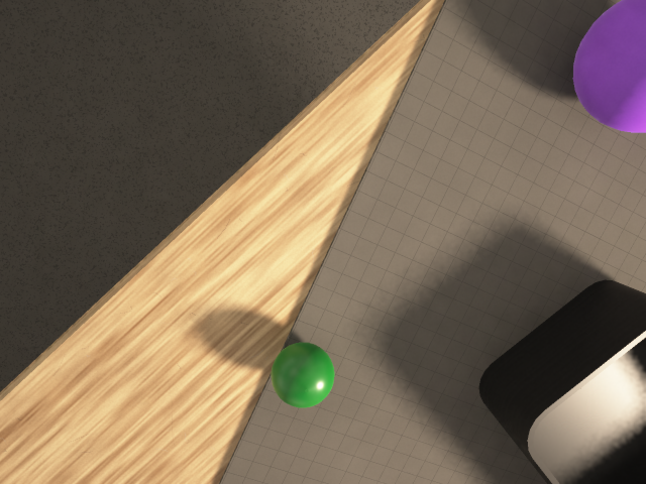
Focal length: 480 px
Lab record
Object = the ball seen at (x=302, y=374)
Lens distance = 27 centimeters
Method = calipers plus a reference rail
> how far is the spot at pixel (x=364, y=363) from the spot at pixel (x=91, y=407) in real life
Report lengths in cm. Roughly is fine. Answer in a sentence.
Measured in 3D, the distance from the spot at pixel (x=91, y=407) to the spot at pixel (x=364, y=363) is 17 centimeters.
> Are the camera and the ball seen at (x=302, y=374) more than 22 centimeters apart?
Yes.
